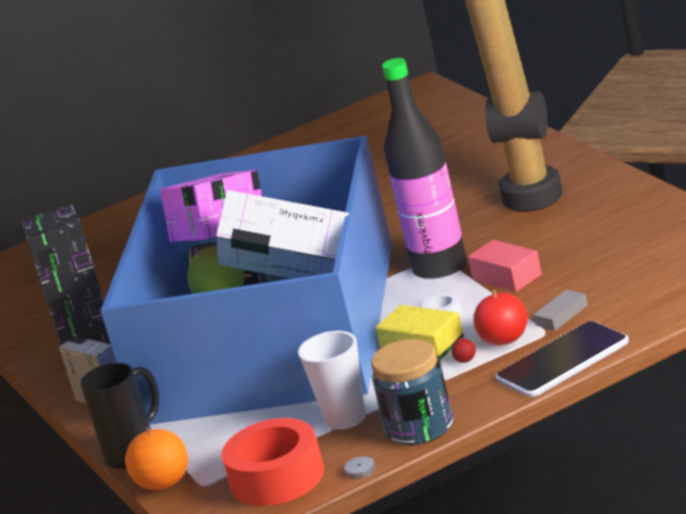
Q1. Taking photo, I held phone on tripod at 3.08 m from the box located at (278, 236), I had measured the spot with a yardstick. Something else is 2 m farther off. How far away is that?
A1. That comes to 5.08 m.

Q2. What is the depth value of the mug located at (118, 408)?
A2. The depth is 2.95 m.

